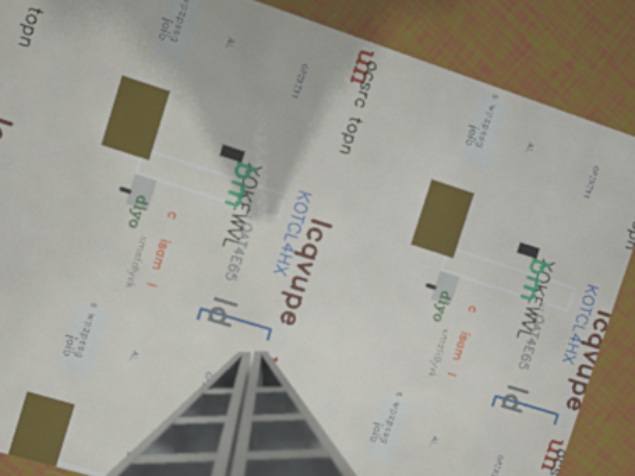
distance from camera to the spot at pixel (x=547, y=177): 19.6 centimetres.
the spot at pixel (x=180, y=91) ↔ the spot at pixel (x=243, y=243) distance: 6.8 centimetres.
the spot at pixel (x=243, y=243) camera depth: 17.9 centimetres.
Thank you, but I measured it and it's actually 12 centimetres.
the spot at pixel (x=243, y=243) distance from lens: 12 centimetres.
